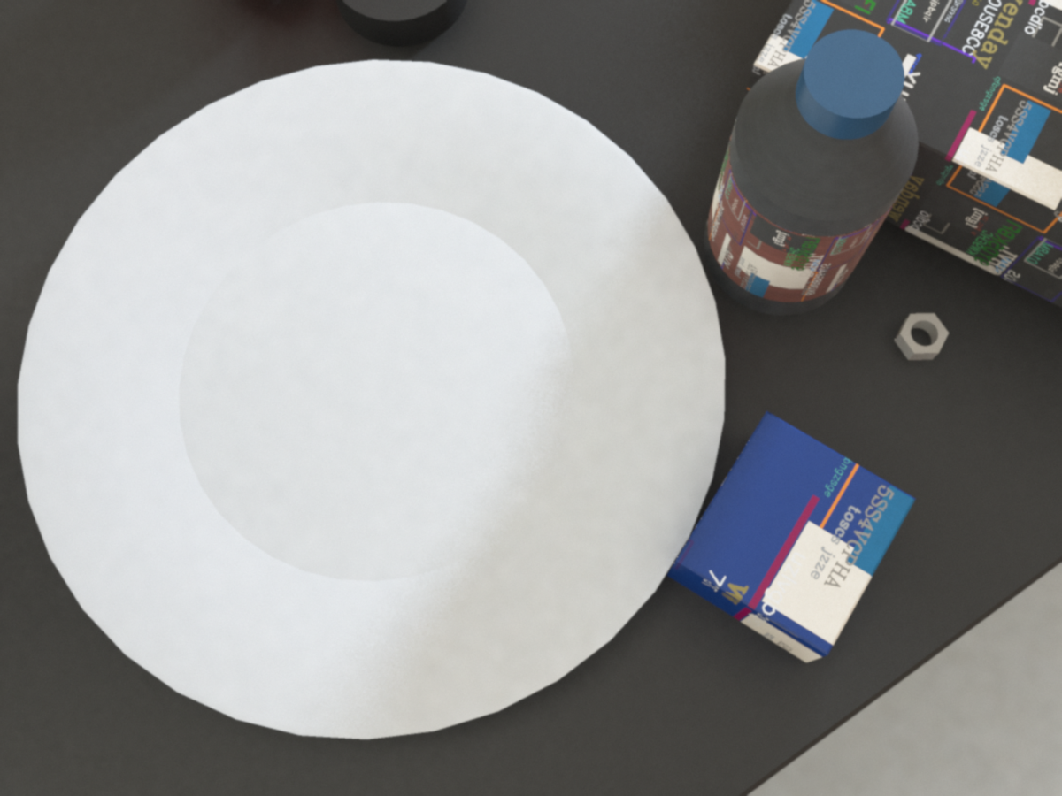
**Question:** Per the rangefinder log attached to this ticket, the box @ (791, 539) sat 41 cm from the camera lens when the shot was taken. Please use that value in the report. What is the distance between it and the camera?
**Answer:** 41 cm

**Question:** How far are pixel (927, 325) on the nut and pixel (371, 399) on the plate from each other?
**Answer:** 21.8 cm

